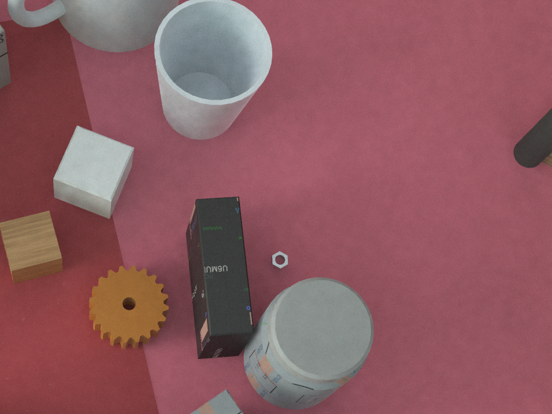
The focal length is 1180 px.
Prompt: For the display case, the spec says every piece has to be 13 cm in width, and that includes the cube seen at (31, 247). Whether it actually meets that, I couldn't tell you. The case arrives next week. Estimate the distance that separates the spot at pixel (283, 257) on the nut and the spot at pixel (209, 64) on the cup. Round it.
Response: It comes to 13 cm.

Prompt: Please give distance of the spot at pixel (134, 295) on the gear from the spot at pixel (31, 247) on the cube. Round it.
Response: The distance is about 7 cm.

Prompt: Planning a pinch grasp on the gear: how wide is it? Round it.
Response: I'd estimate 4 cm.

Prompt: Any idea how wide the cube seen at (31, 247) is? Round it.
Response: 3 cm, roughly.

